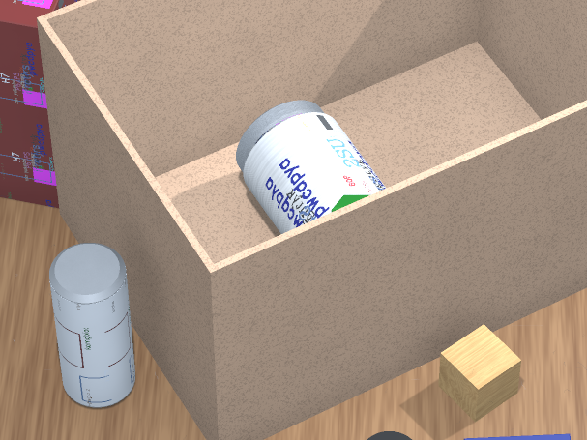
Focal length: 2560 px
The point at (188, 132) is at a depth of 1.98 m.
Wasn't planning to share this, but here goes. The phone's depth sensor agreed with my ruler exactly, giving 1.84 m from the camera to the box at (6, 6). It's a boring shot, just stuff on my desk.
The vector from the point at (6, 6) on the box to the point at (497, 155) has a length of 0.37 m.
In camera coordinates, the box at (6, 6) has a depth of 1.84 m.
